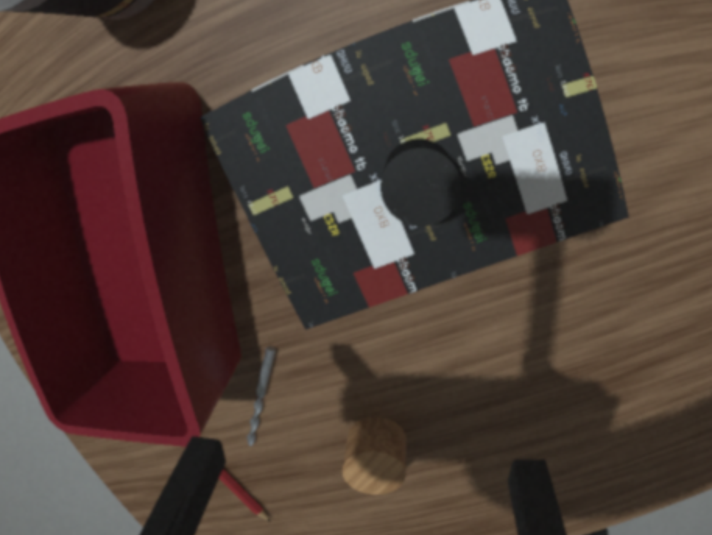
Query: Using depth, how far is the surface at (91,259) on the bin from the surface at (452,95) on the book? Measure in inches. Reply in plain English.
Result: Around 8.9 inches.
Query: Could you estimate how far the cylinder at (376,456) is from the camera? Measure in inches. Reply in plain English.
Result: 10.4 inches, roughly.
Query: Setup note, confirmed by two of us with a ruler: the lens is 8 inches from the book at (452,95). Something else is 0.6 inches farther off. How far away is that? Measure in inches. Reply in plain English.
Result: It works out to 8.6 inches.
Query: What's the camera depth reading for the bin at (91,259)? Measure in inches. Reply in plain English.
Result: 10.6 inches.
